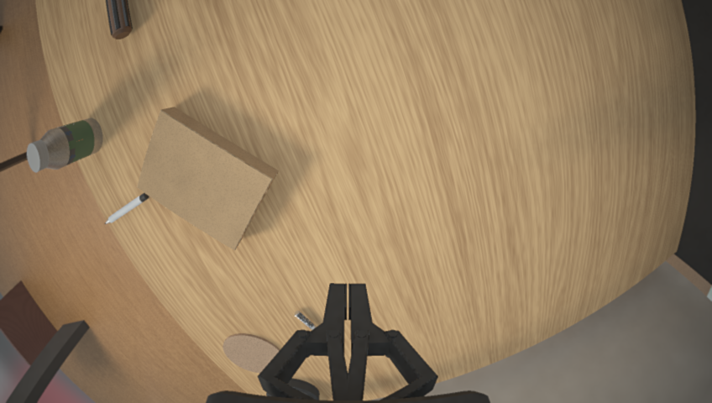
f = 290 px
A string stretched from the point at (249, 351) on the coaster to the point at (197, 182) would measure 27 centimeters.
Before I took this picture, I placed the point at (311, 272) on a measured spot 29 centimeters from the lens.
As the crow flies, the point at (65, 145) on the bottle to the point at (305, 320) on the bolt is 31 centimeters.
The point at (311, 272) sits 29 centimeters from the camera.
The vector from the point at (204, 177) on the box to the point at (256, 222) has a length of 7 centimeters.
